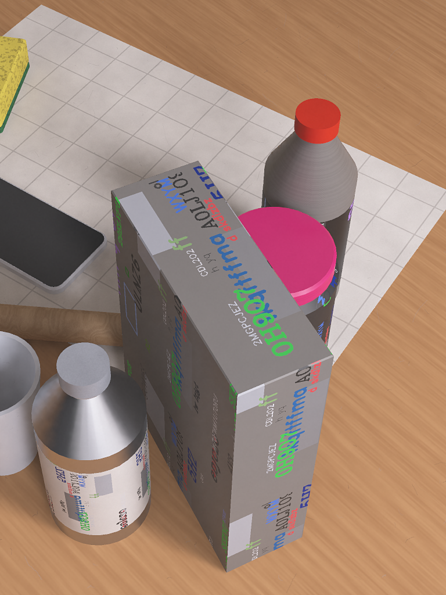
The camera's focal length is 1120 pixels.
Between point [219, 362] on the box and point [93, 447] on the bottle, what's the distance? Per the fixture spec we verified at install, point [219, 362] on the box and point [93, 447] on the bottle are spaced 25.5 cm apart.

25.5 cm

